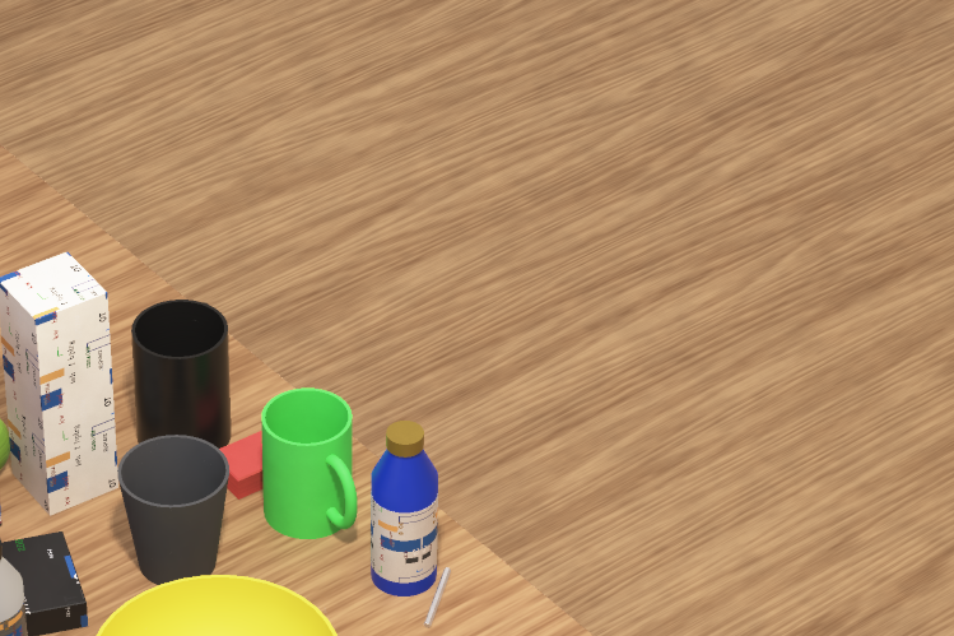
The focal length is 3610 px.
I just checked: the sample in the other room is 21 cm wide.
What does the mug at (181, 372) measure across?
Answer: 8 cm
